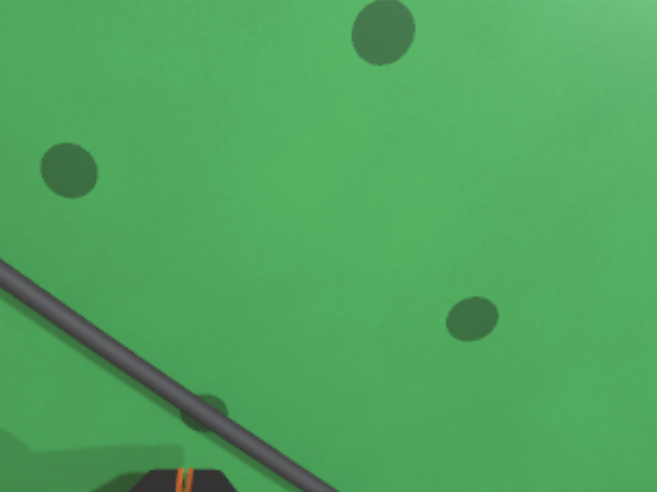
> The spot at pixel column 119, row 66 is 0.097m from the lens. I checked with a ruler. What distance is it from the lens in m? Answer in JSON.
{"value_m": 0.097}
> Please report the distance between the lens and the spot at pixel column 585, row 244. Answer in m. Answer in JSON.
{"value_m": 0.118}
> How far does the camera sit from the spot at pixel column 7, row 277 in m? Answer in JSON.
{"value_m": 0.103}
